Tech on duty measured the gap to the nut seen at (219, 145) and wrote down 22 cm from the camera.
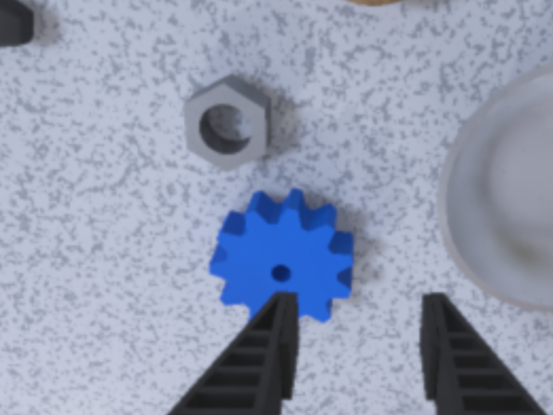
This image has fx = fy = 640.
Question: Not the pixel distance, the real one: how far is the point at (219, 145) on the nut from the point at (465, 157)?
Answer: I get 8.2 cm.

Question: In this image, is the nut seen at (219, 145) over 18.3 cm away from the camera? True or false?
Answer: true

